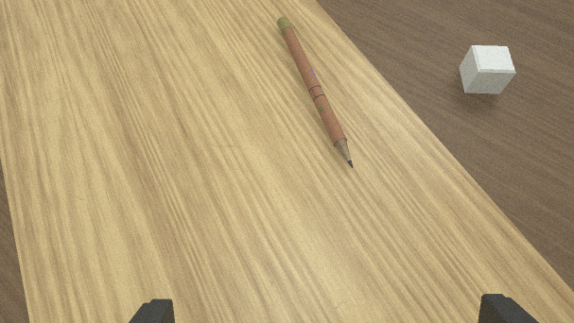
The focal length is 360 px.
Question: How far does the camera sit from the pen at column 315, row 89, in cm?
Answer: It's 24 centimeters away.

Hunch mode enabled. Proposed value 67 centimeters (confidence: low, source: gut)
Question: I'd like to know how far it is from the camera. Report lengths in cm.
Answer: It's about 24 centimeters away.

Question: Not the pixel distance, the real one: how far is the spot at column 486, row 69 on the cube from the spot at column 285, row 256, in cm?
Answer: It comes to 17 centimeters.

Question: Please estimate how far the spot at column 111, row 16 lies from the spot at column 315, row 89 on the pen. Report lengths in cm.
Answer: roughly 18 centimeters

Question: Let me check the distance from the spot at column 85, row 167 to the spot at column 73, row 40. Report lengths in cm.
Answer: That's roughly 12 centimeters.

